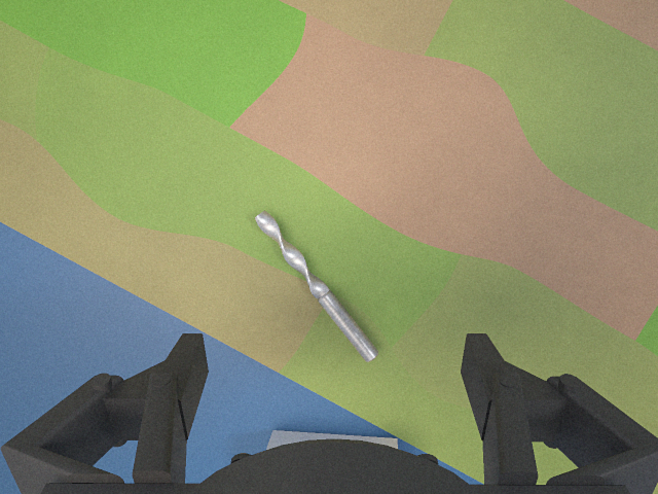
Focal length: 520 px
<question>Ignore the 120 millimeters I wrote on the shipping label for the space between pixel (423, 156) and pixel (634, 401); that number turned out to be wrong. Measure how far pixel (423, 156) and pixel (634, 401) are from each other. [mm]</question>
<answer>134 millimeters</answer>
